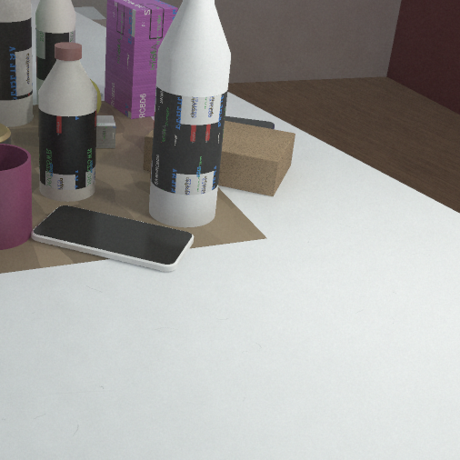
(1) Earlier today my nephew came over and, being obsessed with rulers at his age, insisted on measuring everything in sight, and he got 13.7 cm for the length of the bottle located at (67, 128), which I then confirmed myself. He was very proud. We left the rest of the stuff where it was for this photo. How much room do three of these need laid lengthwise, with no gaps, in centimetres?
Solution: 41.1 cm.
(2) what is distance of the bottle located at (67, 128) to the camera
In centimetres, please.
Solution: 62.1 cm.
